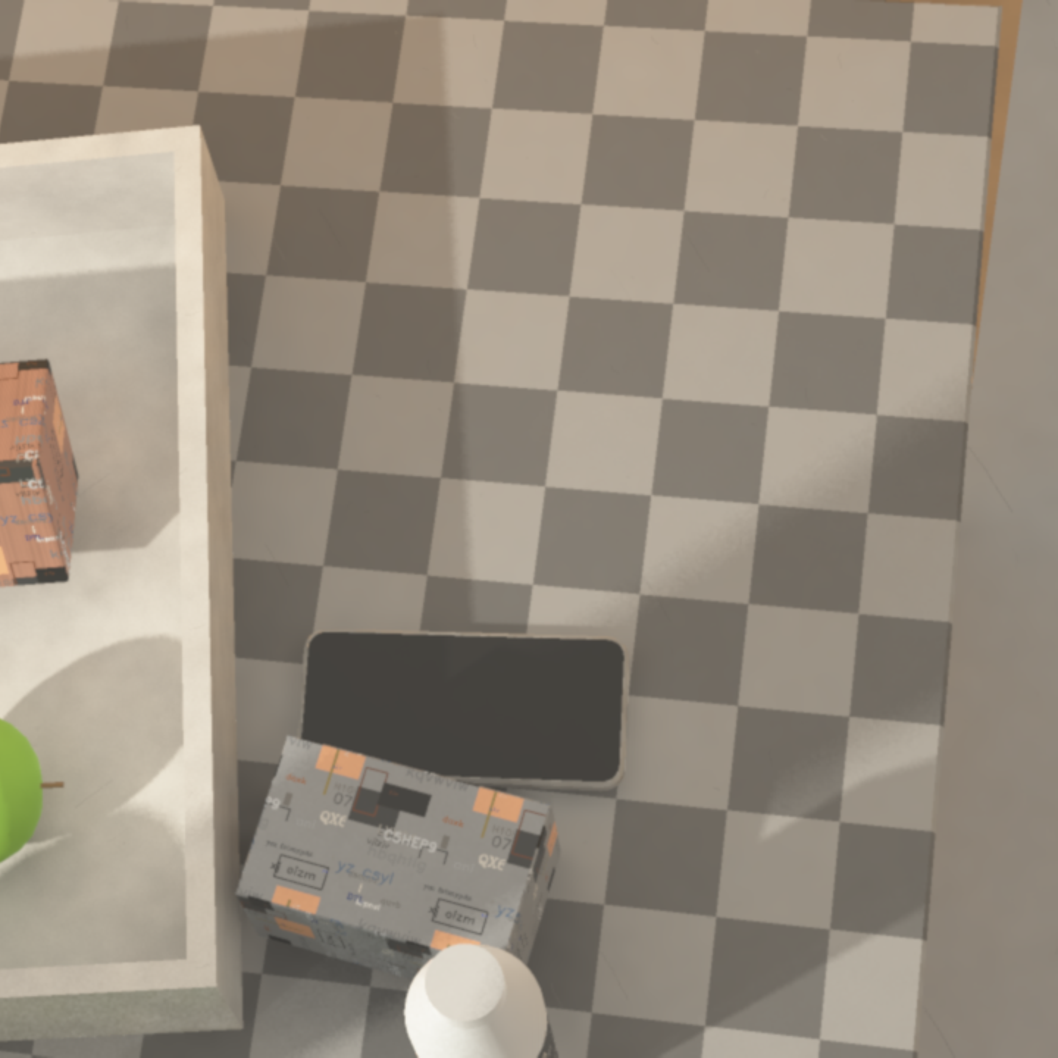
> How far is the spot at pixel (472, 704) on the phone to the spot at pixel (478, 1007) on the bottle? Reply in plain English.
The 3D distance between the spot at pixel (472, 704) on the phone and the spot at pixel (478, 1007) on the bottle comes to 0.23 meters.
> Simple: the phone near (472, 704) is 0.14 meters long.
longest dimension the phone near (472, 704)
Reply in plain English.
The longest visible dimension of the phone near (472, 704) is 0.14 meters.
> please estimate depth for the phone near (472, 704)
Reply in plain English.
Along the camera's viewing axis, the phone near (472, 704) is 1.44 meters out.
